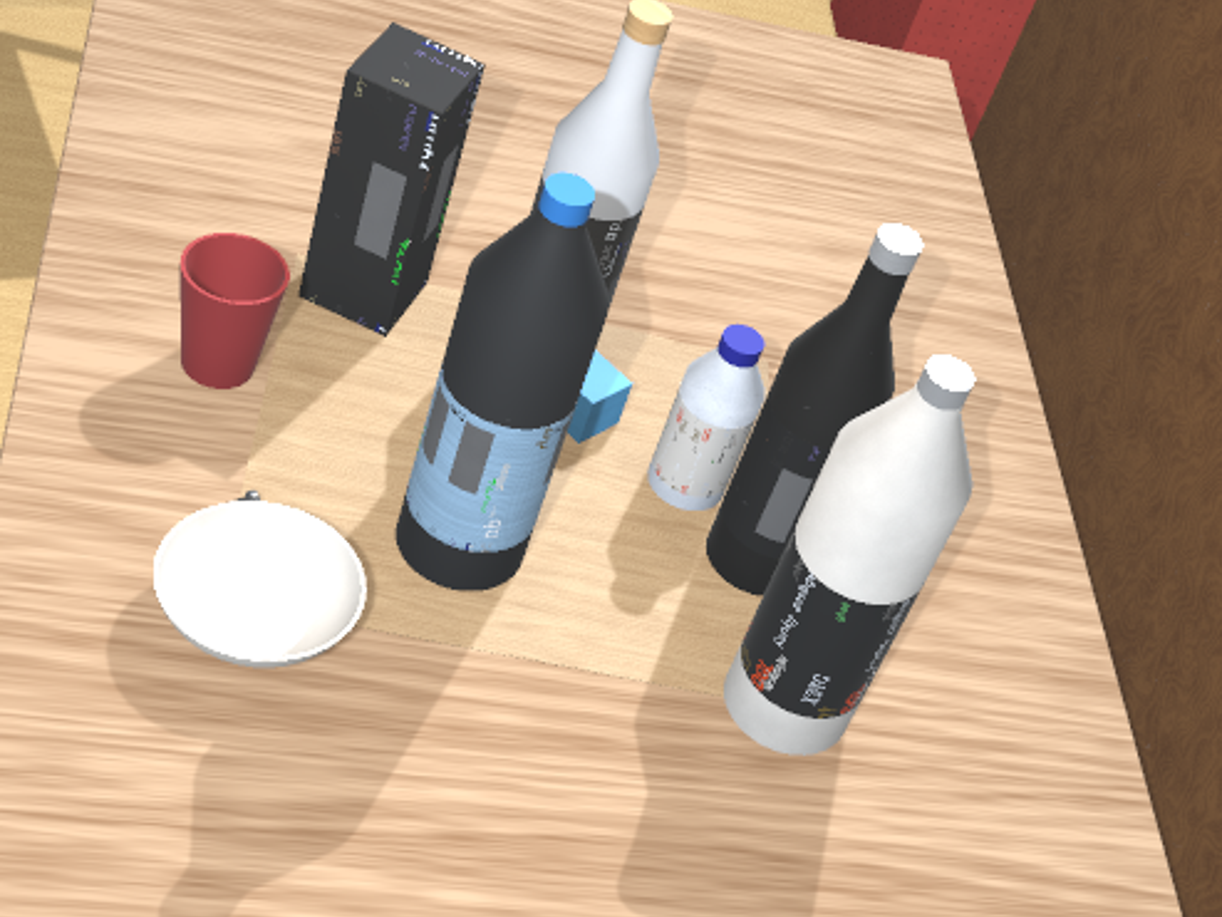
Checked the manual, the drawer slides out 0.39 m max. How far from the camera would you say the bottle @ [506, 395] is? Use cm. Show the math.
True size ≈ 8.5 cm
Endpoints: (444, 359), (575, 402)
Size in the image = sqrt((575 - 444)^2 + (402 - 359)^2) = 138 px
Focal length ≈ 2140 px
Distance = focal length * true size / size in the image = 2140 * 8.5 / 138 = 131.8 cm
